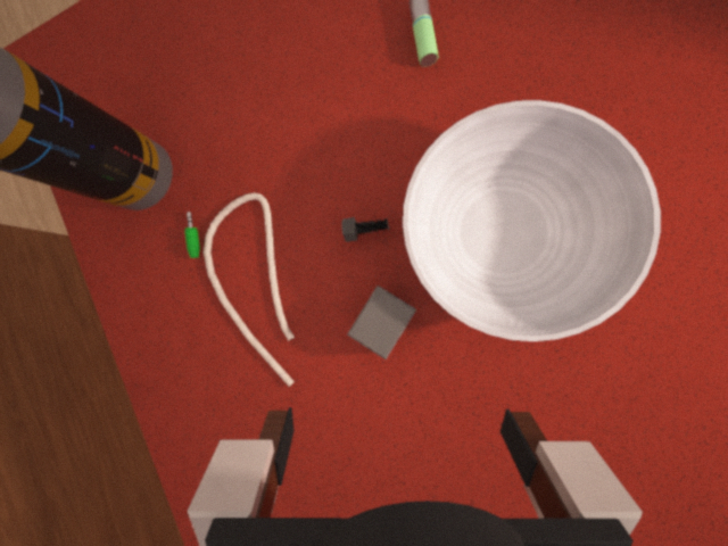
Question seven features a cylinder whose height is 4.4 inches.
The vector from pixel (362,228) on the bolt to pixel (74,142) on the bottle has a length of 7.2 inches.
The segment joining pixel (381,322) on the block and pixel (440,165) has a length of 4.4 inches.
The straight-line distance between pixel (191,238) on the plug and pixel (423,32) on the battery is 9.3 inches.
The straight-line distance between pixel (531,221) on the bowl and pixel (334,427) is 8.3 inches.
